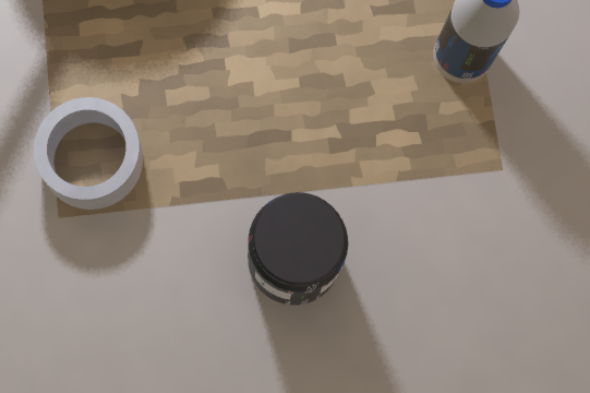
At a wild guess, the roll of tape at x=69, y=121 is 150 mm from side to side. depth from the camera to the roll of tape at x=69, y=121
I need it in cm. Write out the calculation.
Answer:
Actual size ≈ 9.8 cm
Edge pixels: (42, 176), (135, 130)
Apparent size = sqrt((135 - 42)^2 + (176 - 130)^2) = 104 px
Focal length ≈ 1230 px
Distance from the camera = focal length * actual size / apparent size = 1230 * 9.8 / 104 = 115.9 cm
